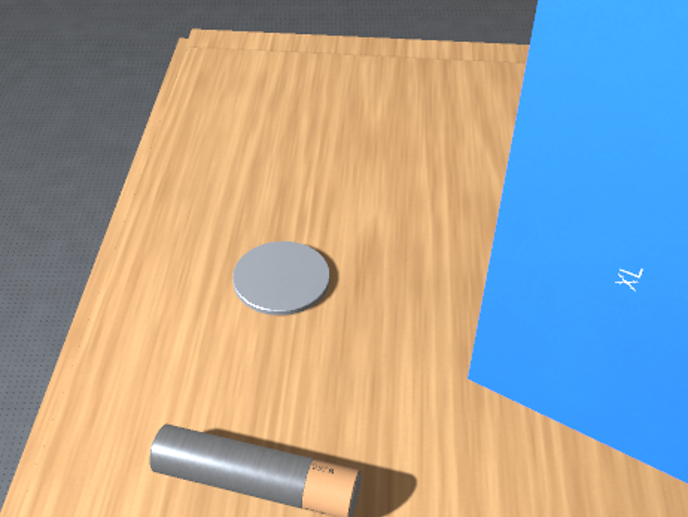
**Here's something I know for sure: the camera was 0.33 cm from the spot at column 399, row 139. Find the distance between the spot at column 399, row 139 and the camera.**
I think there's been a mix-up: it looks like 27.3 cm, not 0.33 cm.

